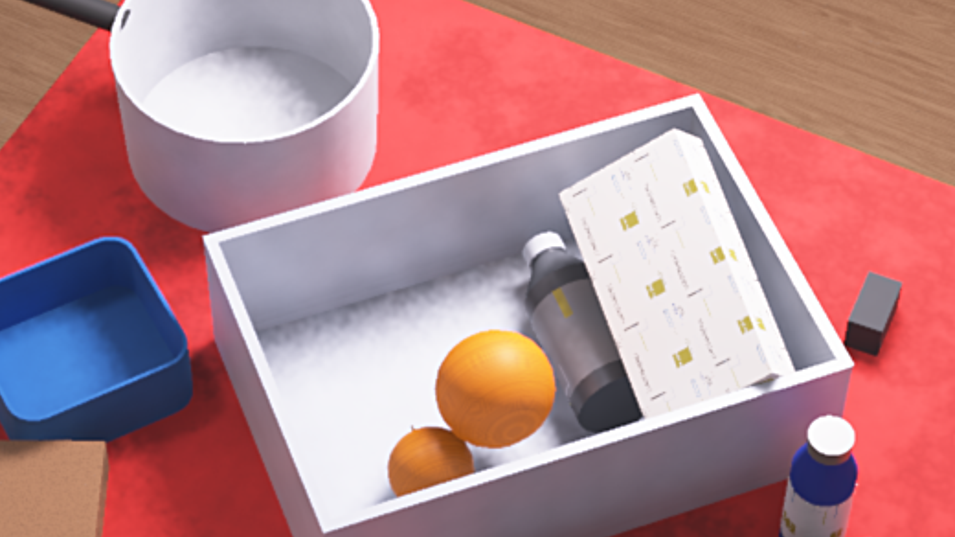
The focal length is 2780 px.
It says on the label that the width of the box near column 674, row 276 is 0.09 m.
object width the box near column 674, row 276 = 0.09 m.
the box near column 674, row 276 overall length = 0.16 m.
